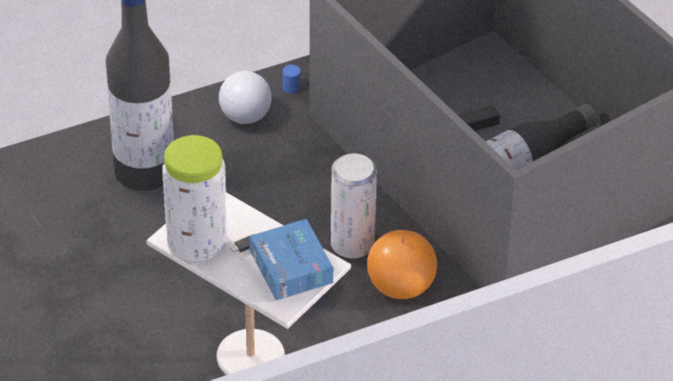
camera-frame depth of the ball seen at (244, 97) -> about 3.01m
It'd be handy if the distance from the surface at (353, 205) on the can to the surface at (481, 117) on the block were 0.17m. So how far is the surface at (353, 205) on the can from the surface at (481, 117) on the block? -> about 0.29m
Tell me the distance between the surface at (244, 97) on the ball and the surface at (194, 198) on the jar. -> about 0.46m
